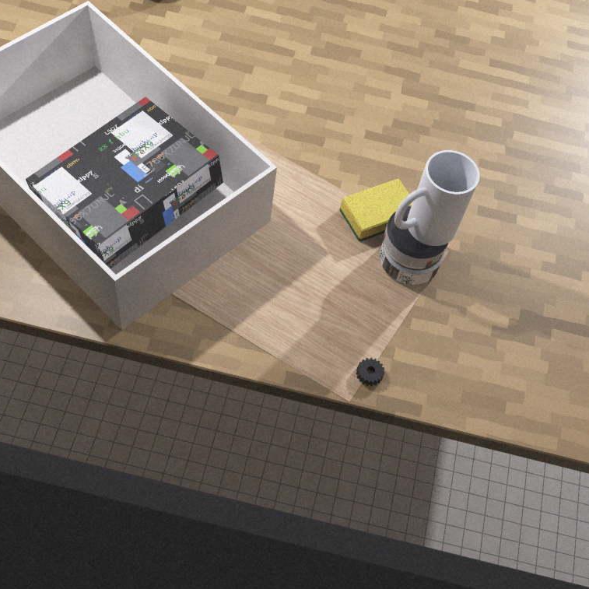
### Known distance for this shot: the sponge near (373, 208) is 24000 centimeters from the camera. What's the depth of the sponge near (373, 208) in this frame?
That 24000 centimeters doesn't fit this picture. I'd estimate 126.1 centimeters.

